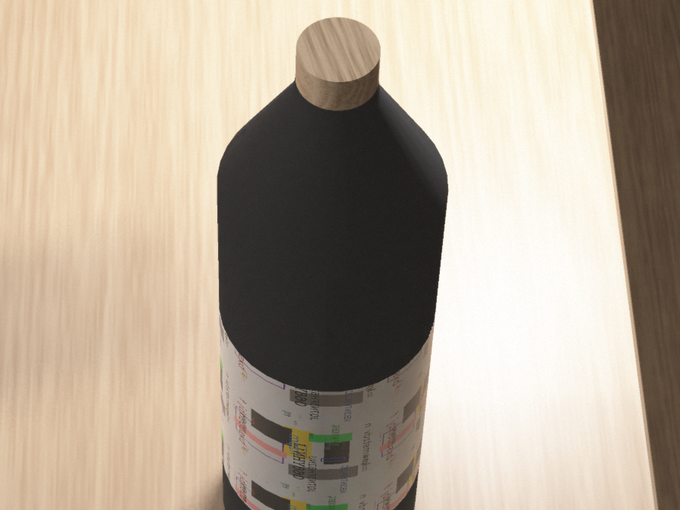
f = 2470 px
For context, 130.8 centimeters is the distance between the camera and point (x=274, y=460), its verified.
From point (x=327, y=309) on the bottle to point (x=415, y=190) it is 7.3 centimeters.
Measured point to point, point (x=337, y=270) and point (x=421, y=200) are 5.2 centimeters apart.
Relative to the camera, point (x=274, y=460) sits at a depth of 130.8 centimeters.
